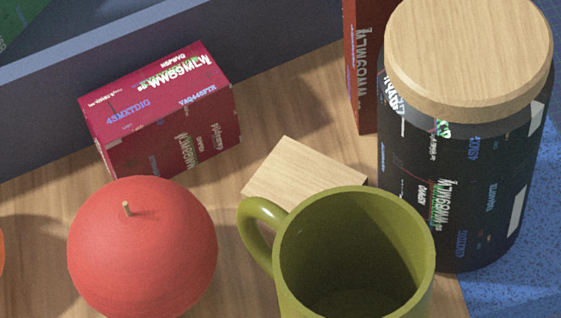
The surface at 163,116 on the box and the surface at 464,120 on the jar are 173 millimeters apart.
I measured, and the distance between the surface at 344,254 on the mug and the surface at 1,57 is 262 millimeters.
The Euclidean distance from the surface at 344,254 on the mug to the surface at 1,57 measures 262 millimeters.
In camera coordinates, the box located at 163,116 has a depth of 526 millimeters.
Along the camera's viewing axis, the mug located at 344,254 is 488 millimeters out.
